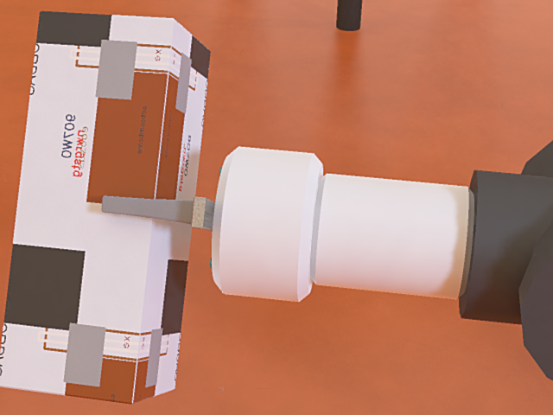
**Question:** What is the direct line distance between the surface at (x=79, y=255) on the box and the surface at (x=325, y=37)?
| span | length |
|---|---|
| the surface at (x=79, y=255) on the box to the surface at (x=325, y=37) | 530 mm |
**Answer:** 530 mm

